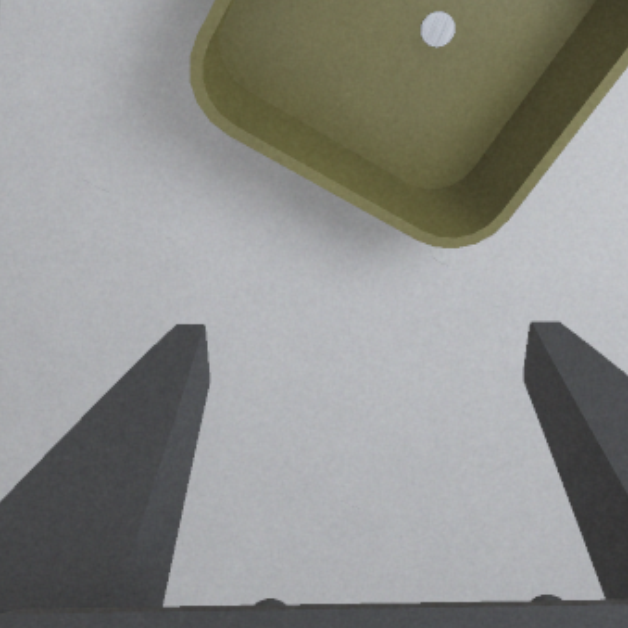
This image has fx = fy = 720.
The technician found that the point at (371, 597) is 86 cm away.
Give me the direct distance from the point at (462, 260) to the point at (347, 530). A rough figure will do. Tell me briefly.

Straight line: 34 cm.

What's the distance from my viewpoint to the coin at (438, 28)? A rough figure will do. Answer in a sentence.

That's 52 cm.

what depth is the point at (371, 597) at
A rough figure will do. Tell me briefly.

86 cm, as you mentioned.

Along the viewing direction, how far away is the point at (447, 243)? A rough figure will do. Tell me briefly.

51 cm.

